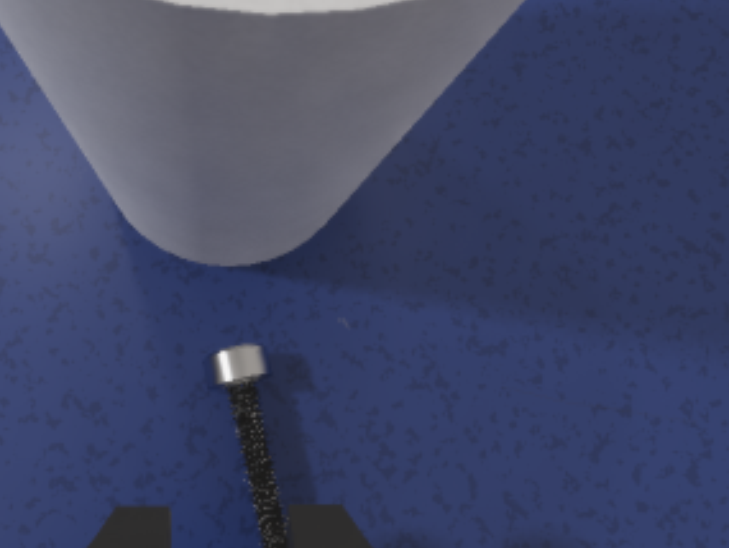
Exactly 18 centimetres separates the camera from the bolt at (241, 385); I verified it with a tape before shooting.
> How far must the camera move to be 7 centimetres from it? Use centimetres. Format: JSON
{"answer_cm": 11}
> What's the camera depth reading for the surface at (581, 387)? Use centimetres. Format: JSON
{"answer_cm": 20.4}
